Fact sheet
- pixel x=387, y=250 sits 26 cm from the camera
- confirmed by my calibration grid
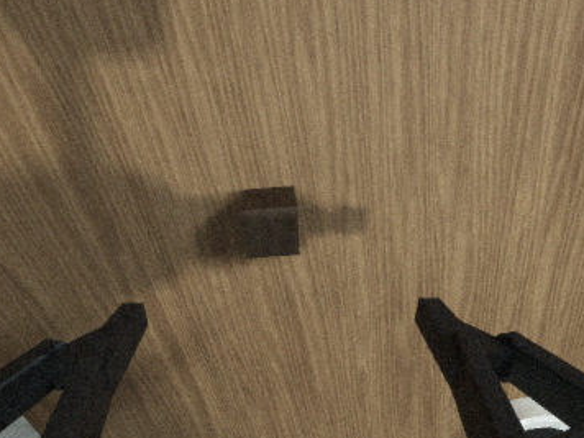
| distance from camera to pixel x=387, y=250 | 26 cm. |
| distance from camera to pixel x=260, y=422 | 35.2 cm. |
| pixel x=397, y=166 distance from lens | 22.9 cm. |
